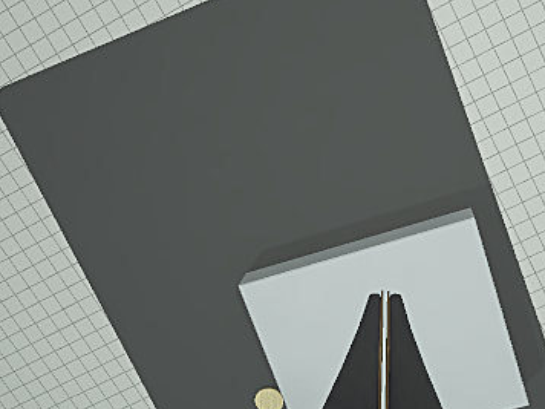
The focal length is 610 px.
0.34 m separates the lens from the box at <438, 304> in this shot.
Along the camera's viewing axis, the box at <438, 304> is 0.34 m out.
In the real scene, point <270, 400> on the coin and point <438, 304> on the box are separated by 0.13 m, point to point.
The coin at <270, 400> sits 0.4 m from the camera.
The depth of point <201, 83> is 0.36 m.
